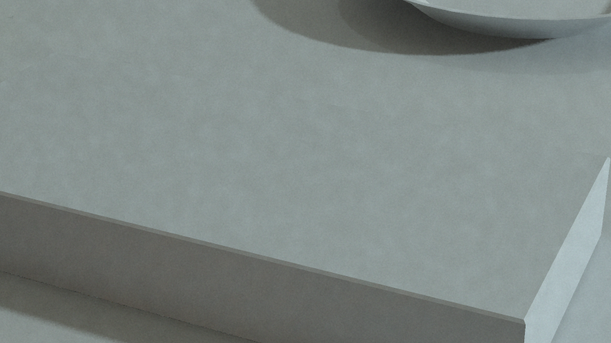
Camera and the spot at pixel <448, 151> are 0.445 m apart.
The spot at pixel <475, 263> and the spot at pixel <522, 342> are 0.035 m apart.
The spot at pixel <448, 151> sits 0.445 m from the camera.
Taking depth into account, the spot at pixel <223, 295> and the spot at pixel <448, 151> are 0.11 m apart.
